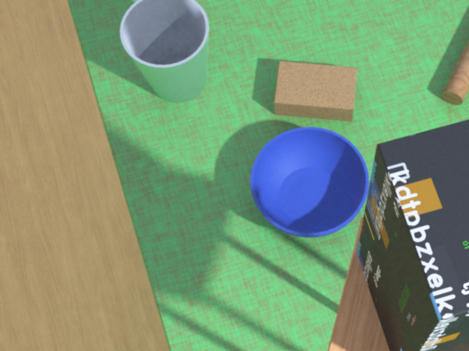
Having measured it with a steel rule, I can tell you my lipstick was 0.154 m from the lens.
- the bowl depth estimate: 0.855 m
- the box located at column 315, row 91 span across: 0.058 m
